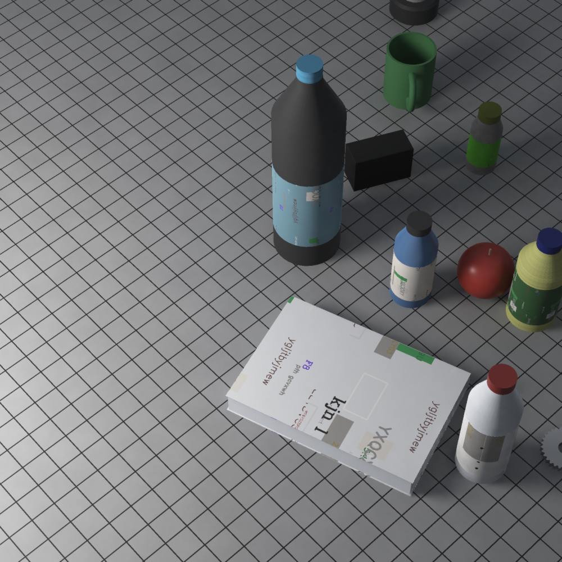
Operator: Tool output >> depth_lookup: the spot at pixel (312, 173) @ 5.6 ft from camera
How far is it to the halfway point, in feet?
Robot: 2.8 ft
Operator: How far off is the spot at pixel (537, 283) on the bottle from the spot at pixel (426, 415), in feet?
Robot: 0.8 ft
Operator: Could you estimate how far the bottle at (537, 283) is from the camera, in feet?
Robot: 5.6 ft
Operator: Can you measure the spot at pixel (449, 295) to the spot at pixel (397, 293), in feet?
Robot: 0.3 ft
